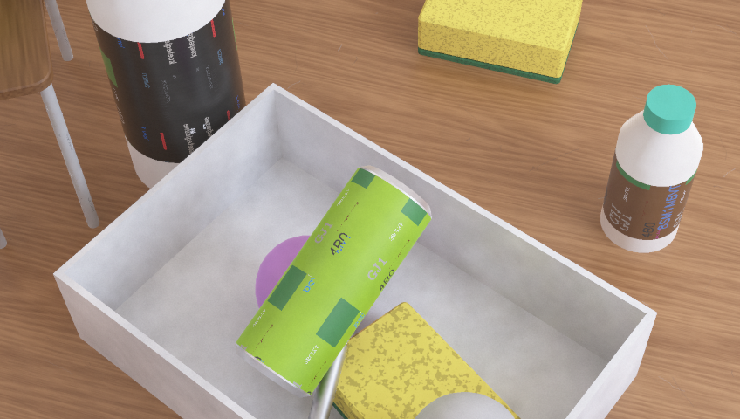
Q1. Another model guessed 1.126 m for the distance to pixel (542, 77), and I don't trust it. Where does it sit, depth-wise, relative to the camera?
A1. 0.886 m.

